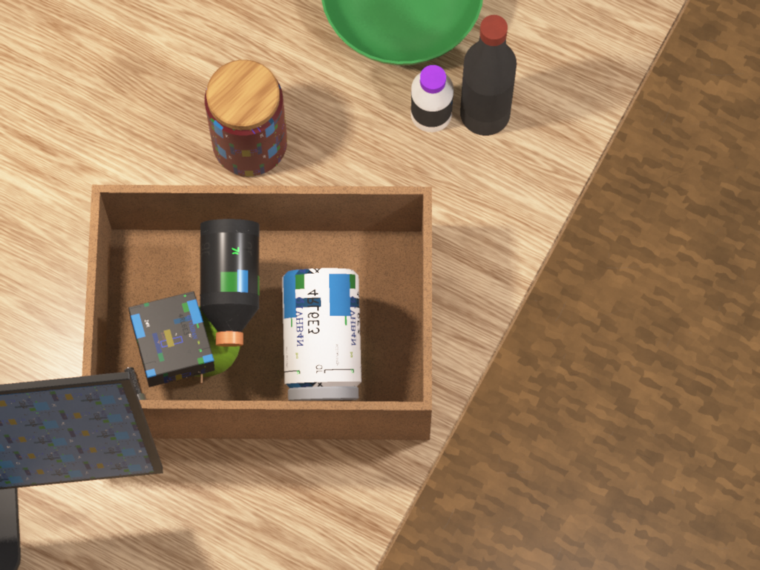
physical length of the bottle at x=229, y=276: 0.14 metres
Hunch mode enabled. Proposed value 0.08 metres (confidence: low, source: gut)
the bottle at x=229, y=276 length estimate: 0.14 metres
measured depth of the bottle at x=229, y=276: 2.5 metres
